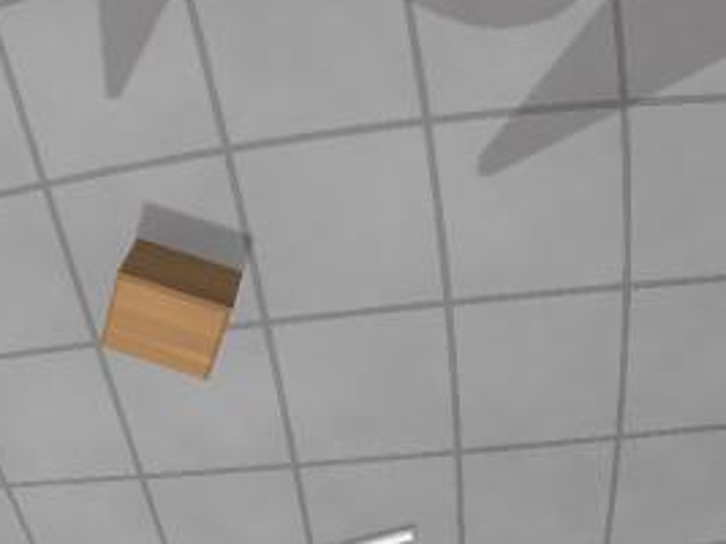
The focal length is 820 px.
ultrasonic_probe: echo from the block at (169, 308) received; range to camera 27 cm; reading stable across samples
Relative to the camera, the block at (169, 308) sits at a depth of 27 cm.
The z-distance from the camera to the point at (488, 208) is 29 cm.
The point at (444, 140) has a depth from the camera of 28 cm.
